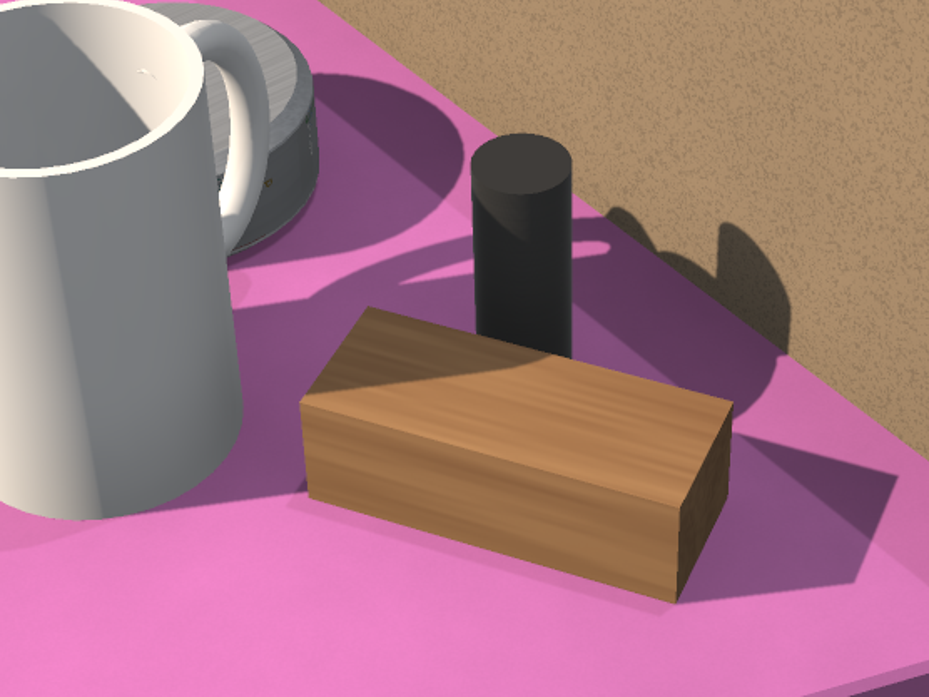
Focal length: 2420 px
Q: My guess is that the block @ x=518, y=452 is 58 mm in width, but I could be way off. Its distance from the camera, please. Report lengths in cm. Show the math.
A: True span ~ 4.8 cm
Opposite edges: (484, 549), (542, 351)
Span in pixels = sqrt((542 - 484)**2 + (549 - 351)**2) = 206 px
Depth = focal length * true span / span in pixels = 2420 * 4.8 / 206 = 56.4 cm
